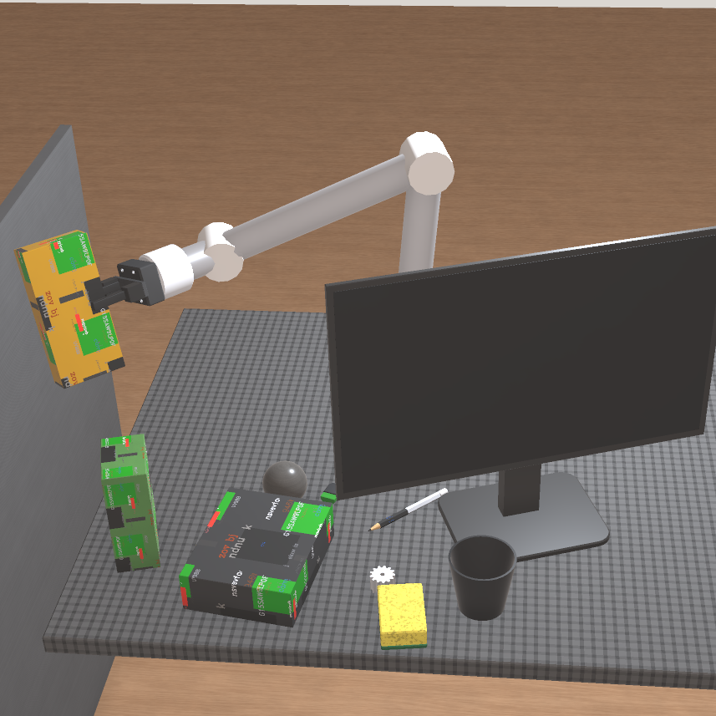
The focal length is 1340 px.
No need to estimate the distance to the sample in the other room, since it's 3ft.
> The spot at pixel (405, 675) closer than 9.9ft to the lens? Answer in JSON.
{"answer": true}
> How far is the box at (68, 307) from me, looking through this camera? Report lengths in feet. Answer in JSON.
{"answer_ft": 6.1}
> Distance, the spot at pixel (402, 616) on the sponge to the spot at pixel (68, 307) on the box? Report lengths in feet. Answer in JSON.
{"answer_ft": 2}
